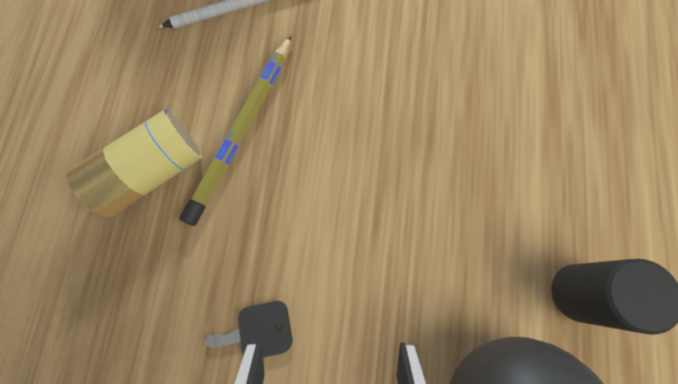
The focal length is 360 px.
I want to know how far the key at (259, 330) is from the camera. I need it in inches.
Roughly 8 inches from the viewpoint.
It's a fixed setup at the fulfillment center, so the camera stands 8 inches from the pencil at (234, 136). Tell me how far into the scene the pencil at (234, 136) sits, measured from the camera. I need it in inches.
It's 8 inches.
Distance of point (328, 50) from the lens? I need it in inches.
9 inches.
